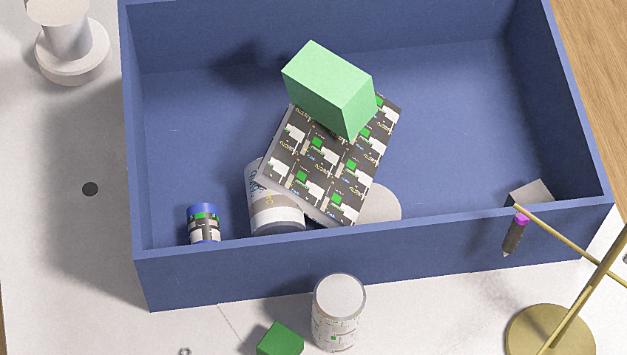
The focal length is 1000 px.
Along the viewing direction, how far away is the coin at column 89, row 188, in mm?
1430 mm
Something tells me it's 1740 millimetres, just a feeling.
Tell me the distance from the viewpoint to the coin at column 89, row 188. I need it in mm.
1430 mm
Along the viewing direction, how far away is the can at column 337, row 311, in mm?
1217 mm
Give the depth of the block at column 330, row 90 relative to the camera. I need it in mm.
1295 mm
